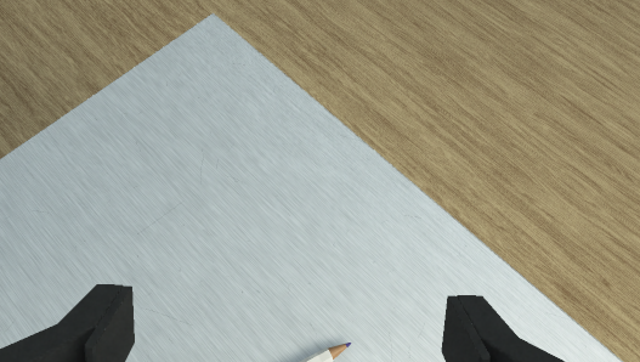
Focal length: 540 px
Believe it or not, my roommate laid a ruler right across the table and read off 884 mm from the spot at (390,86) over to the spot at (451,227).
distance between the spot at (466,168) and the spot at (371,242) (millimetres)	828
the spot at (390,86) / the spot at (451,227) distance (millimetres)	884
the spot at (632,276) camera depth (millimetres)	977
